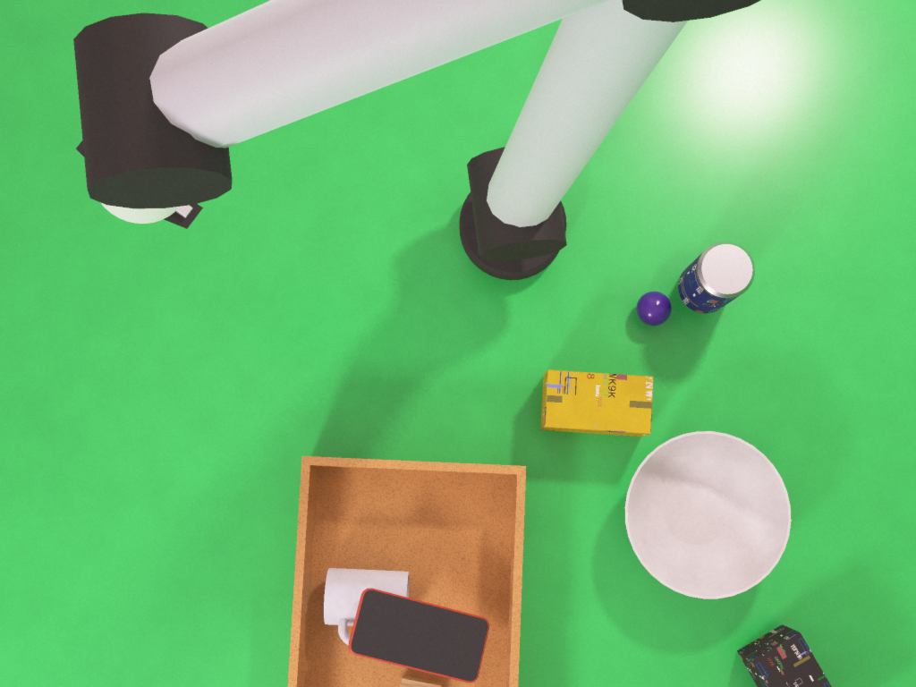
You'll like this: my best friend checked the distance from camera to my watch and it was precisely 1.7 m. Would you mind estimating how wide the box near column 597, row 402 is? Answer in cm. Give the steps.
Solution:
Depth ≈ 129.7 cm
Edges: (595, 433), (599, 373)
Size in the image = sqrt((599 - 595)^2 + (433 - 373)^2) = 60 px
Focal length ≈ 1110 px
Real size = depth * size in the image / focal length = 129.7 * 60 / 1110 = 7.0 cm
